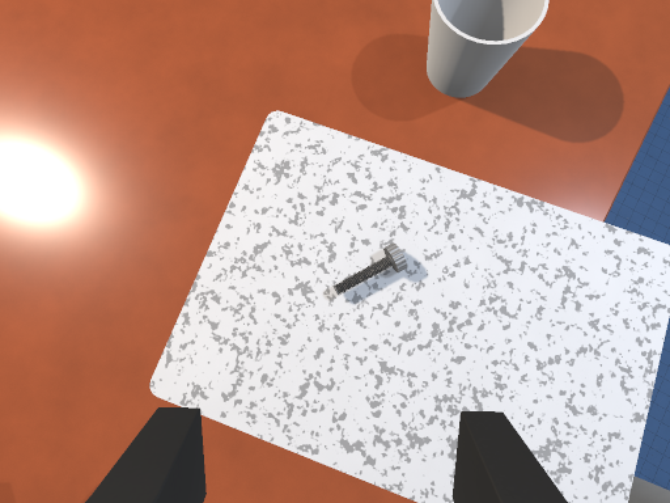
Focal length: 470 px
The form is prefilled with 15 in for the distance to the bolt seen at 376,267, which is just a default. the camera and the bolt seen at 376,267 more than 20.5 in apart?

no

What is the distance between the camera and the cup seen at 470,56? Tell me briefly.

14.2 in, roughly.

